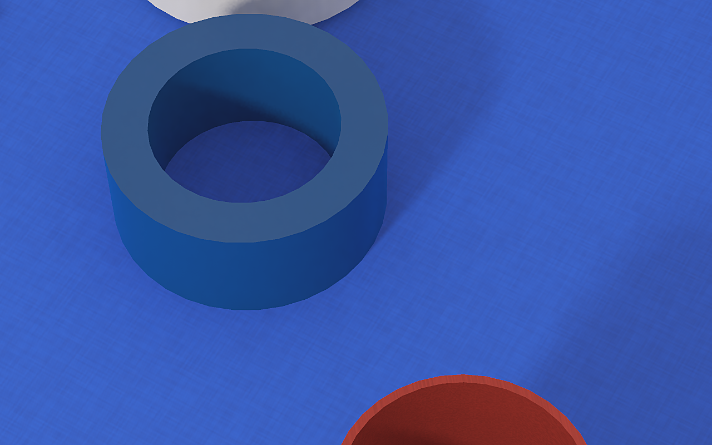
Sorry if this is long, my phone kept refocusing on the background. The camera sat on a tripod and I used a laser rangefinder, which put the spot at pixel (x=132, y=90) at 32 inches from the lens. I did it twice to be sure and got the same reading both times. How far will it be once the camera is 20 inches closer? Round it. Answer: 12 inches
